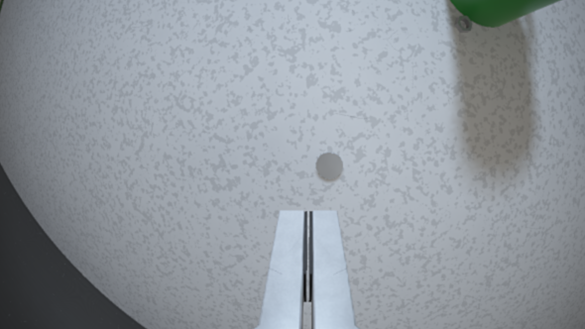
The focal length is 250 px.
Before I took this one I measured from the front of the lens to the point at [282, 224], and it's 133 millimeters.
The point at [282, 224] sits 133 millimeters from the camera.
